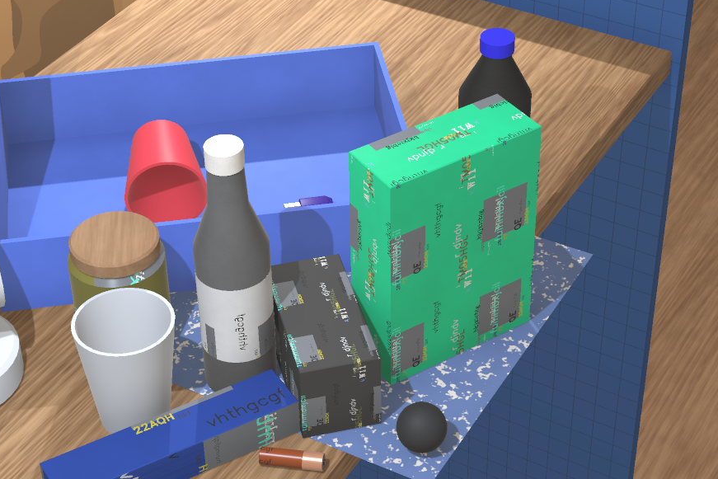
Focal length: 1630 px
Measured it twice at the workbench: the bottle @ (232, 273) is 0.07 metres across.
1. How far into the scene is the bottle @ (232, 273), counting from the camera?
That's 1.51 metres.
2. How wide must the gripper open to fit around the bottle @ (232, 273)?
0.07 metres wide.
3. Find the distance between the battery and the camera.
The depth is 1.52 metres.
